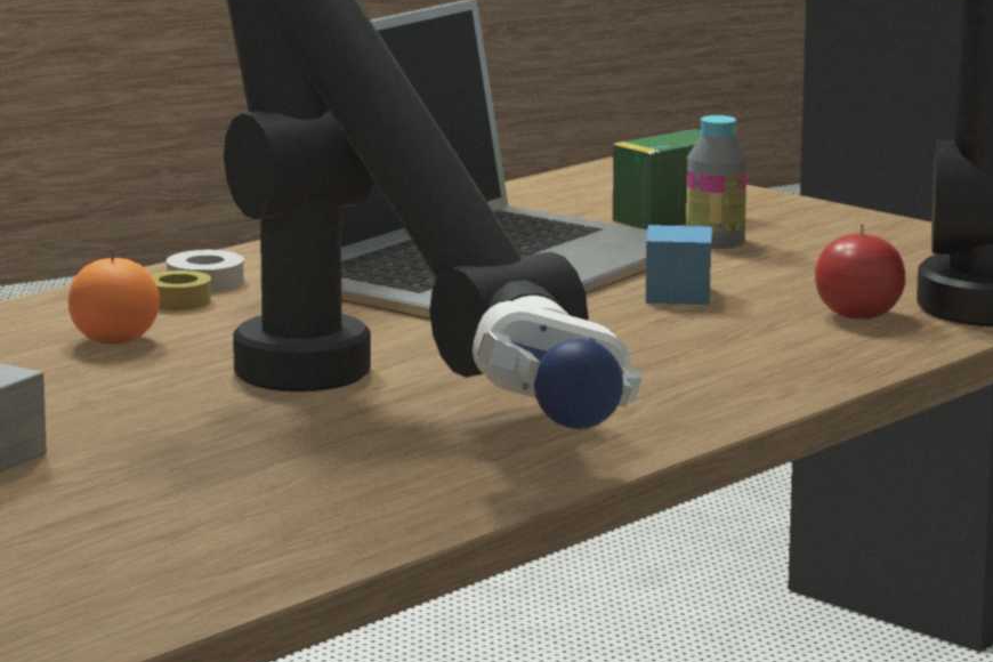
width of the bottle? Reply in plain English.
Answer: The width of the bottle is 0.05 m.
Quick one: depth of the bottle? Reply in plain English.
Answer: The depth of the bottle is 2.39 m.
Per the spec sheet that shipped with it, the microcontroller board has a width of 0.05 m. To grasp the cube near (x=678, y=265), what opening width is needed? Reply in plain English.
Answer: The true width of the cube near (x=678, y=265) is 0.05 m.
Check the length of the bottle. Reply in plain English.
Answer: The span of the bottle along its longest direction is 0.12 m.
